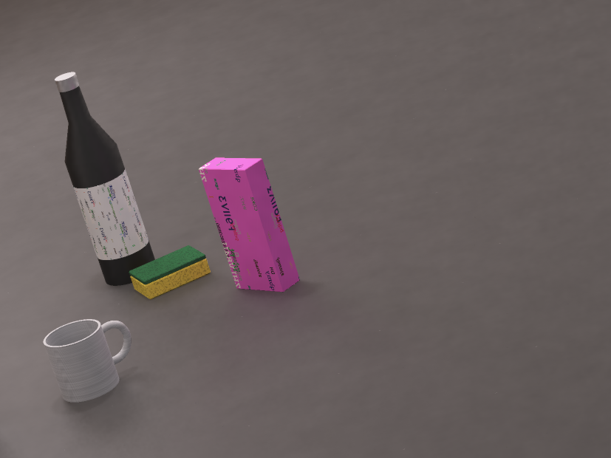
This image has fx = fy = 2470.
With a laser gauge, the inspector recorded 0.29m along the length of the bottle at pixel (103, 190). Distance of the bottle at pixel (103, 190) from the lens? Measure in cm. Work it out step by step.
True size ≈ 29.0 cm (from the question)
Edge pixels: (64, 74), (129, 270)
Size in the image = √((129 − 64)² + (270 − 74)²) = 206 px
Depth = focal length × true size ÷ size in the image = 2470 × 29.0 ÷ 206 = 347.7 cm
